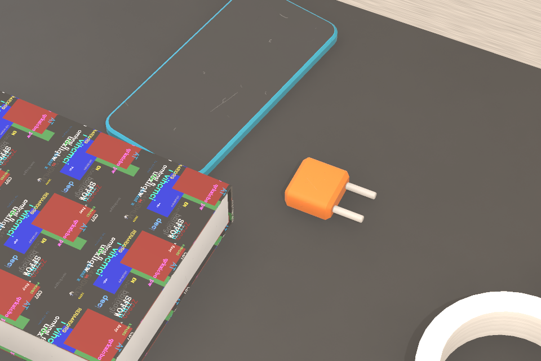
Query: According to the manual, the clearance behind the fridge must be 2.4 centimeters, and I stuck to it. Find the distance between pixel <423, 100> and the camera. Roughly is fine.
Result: 90 centimeters
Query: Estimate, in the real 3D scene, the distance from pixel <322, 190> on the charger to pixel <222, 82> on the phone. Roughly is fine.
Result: 11 centimeters
